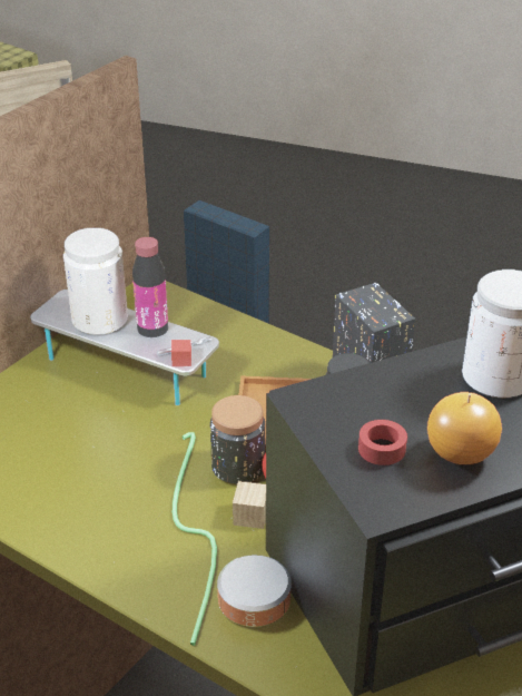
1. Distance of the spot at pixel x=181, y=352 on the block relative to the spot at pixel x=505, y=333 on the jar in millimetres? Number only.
518
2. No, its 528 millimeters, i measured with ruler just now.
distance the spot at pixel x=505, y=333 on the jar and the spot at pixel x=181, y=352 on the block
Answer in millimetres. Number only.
528
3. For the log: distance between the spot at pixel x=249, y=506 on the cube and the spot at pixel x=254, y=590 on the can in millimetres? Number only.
137
